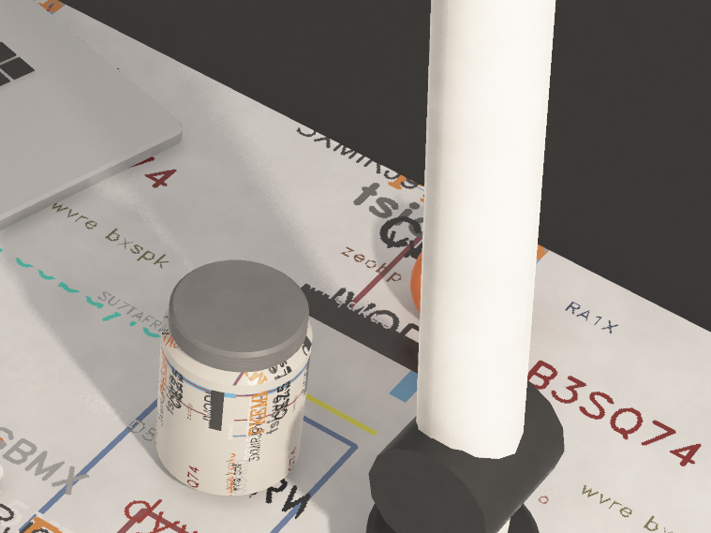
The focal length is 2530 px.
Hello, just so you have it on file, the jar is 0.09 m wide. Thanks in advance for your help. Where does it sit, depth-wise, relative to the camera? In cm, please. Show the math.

Real span = 9.0 cm (as stated)
Endpoints: (159, 373), (306, 382)
Span in the image = sqrt((306 - 159)^2 + (382 - 373)^2) = 147 px
Depth = focal length * real span / span in the image = 2530 * 9.0 / 147 = 154.9 cm
